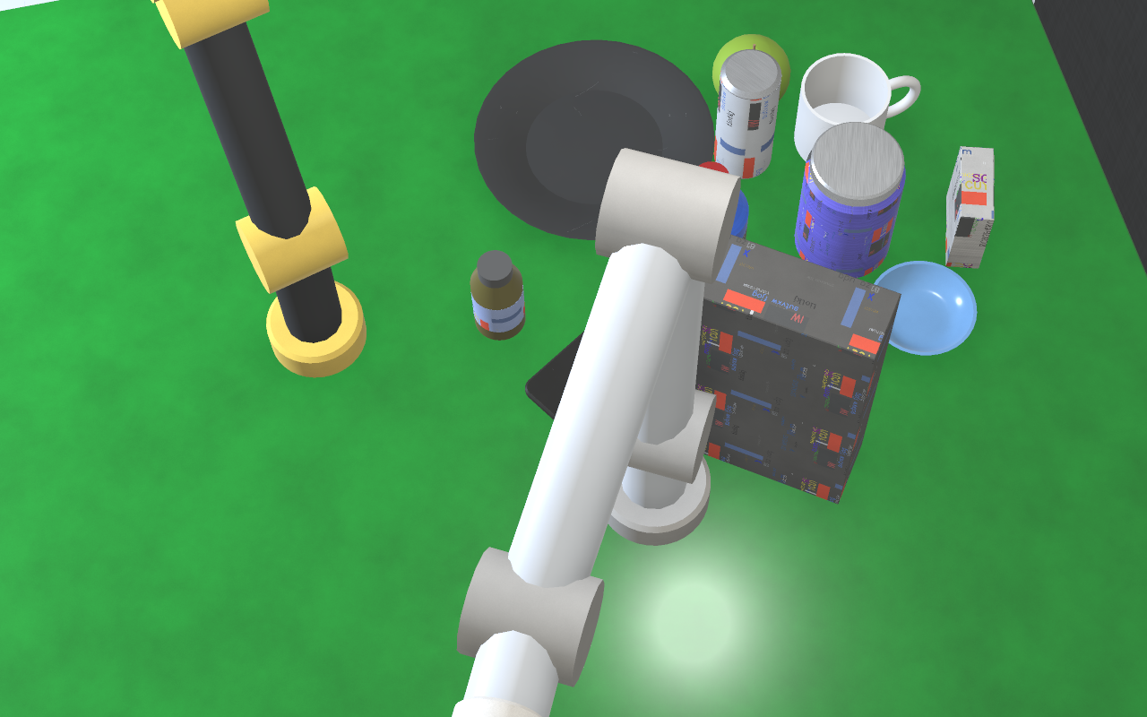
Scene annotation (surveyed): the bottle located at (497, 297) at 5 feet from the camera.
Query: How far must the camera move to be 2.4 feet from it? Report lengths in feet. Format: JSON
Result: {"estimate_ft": 2.6}
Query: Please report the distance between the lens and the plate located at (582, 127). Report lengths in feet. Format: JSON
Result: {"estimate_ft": 5.5}
